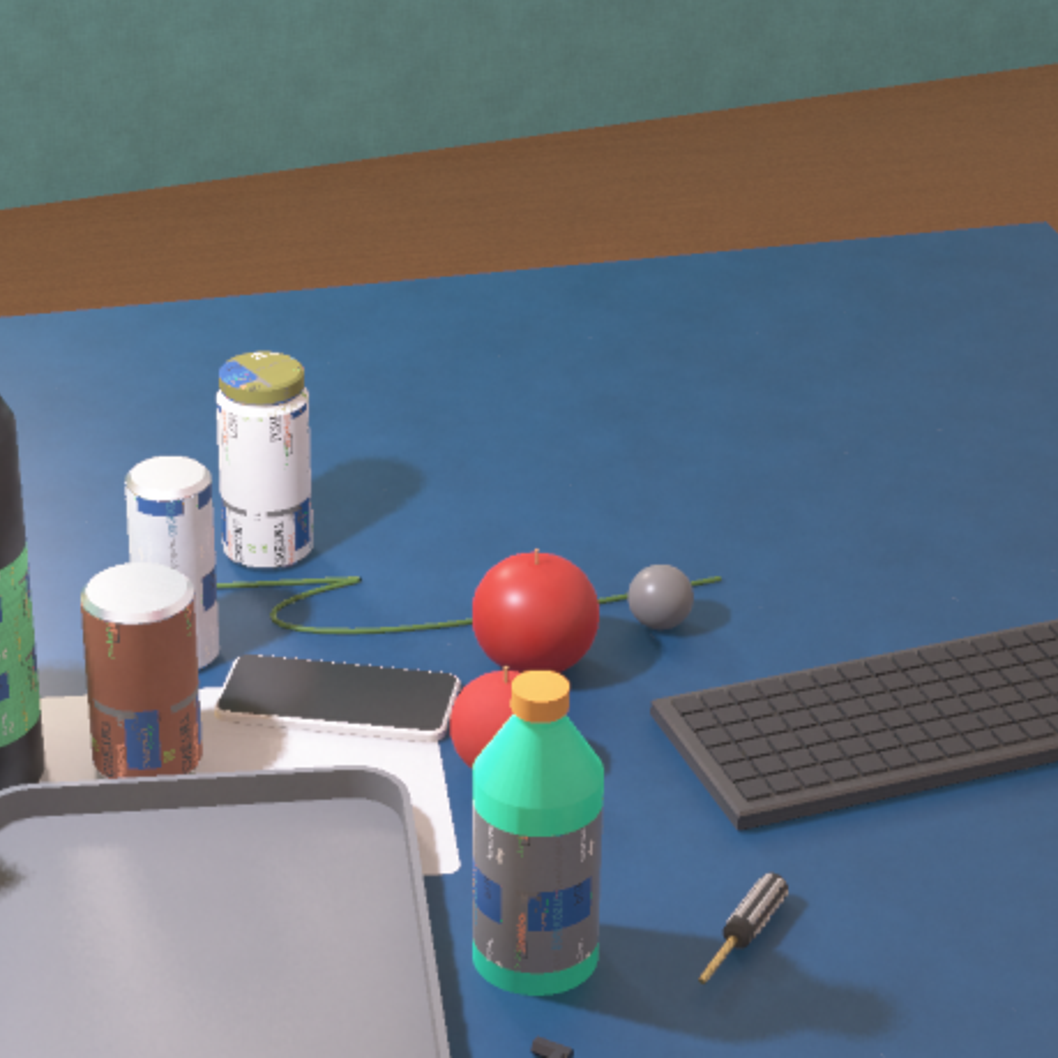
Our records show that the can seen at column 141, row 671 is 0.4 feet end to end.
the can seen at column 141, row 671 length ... 0.4 feet
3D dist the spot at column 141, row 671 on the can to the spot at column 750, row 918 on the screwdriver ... 1.2 feet
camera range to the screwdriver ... 4.8 feet
